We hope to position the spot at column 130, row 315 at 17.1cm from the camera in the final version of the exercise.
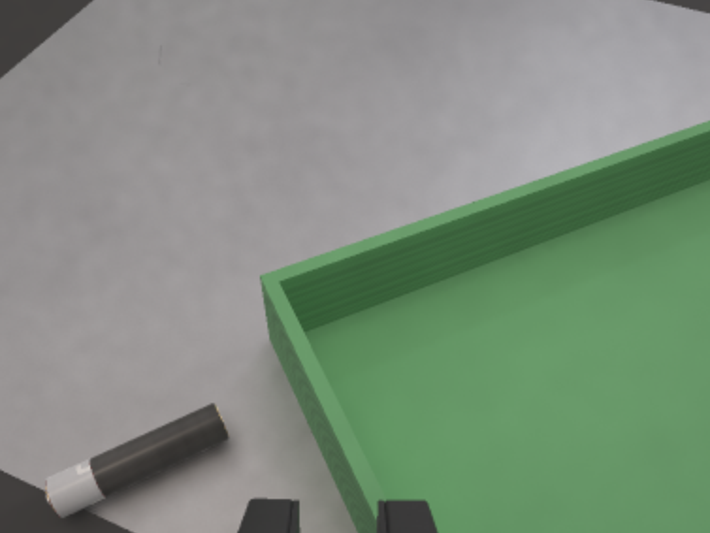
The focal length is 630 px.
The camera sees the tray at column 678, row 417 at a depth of 17.2cm.
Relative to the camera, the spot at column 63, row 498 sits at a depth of 14.6cm.
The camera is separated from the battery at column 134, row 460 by 15.2cm.
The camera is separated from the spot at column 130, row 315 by 18.9cm.
